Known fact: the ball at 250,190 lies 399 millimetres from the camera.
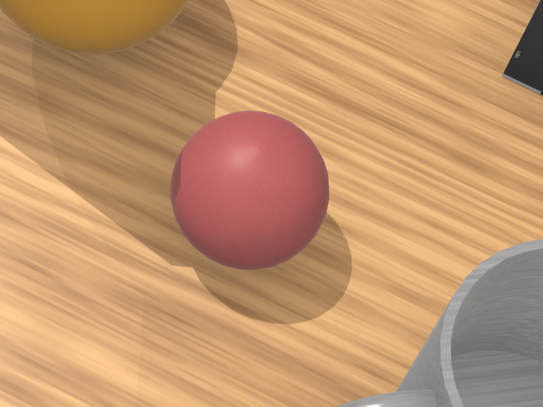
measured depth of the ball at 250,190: 399 millimetres
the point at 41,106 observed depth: 457 millimetres
